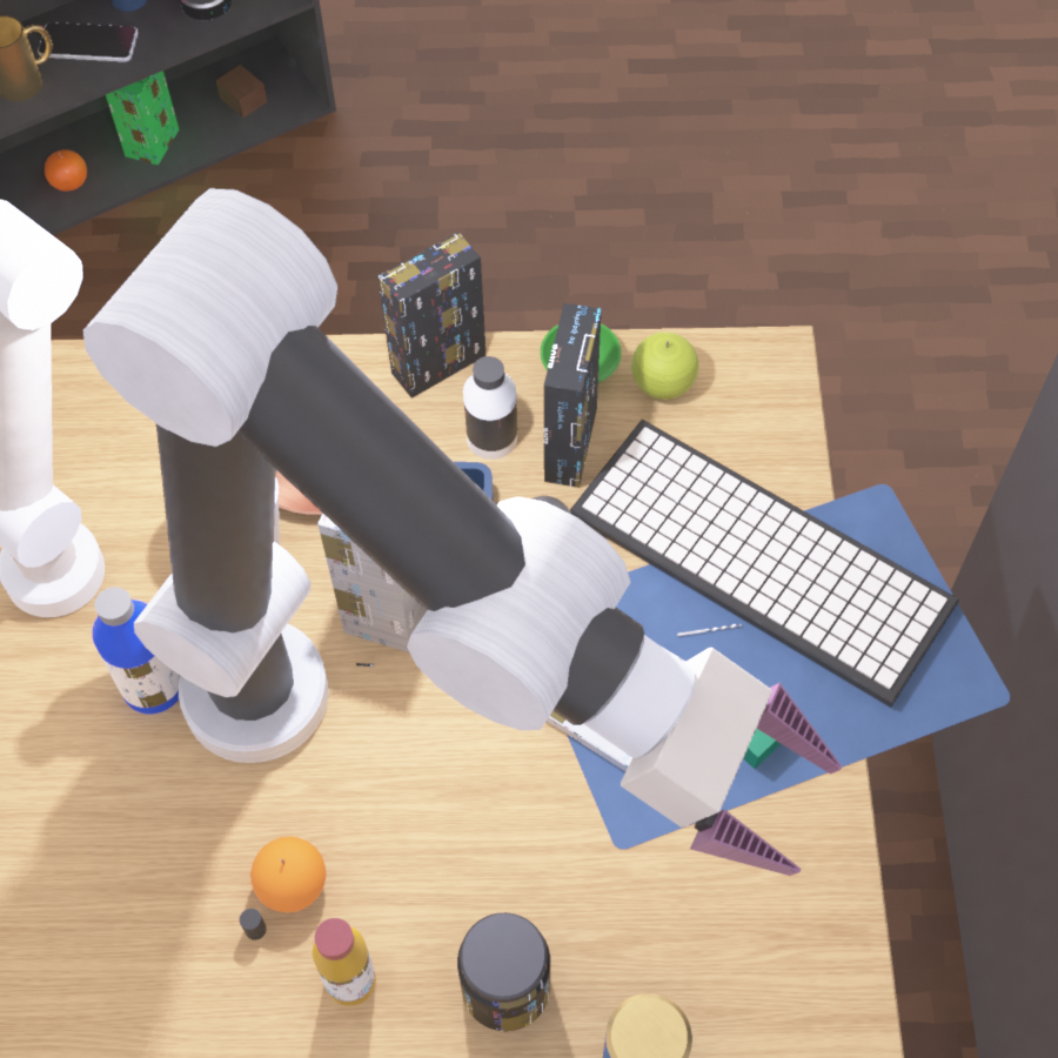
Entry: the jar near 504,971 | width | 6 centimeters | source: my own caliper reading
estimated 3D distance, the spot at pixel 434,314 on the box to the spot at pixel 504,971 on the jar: 53 centimeters
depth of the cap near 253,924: 117 centimeters
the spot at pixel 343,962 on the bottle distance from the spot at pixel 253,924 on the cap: 11 centimeters
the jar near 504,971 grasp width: 6 centimeters
